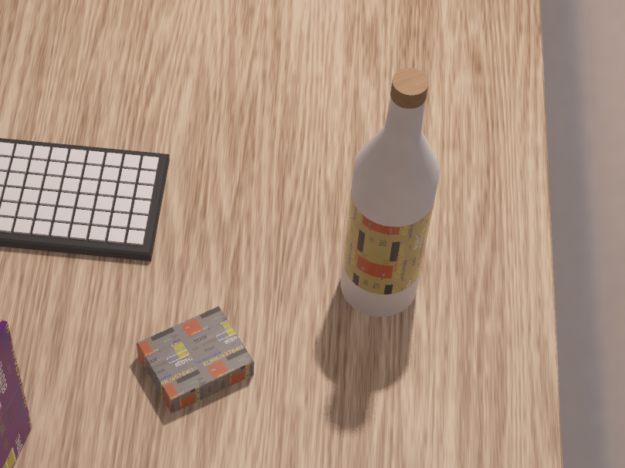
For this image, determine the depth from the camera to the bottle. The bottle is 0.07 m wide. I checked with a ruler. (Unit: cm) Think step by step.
True size ≈ 7.0 cm (given)
Opposite edges: (352, 185), (433, 198)
Size in the image = √((433 - 352)² + (198 - 185)²) = 82 px
Focal length ≈ 1450 px
Depth = focal length × true size / size in the image = 1450 × 7.0 / 82 = 123.8 cm
